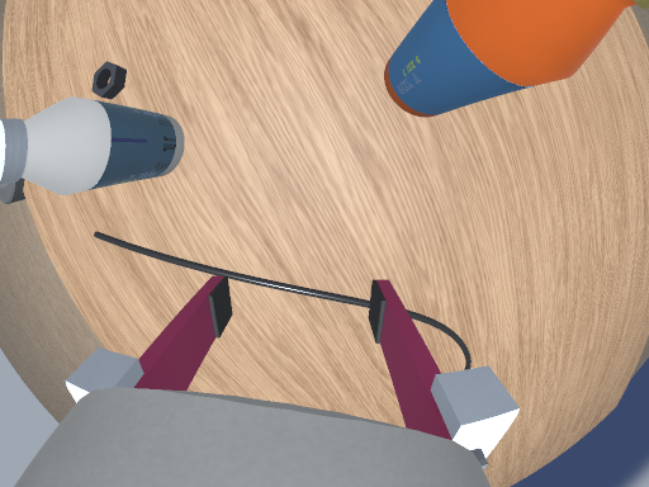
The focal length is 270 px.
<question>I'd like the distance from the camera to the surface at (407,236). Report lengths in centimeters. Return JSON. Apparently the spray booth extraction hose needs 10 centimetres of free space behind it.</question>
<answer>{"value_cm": 22.2}</answer>
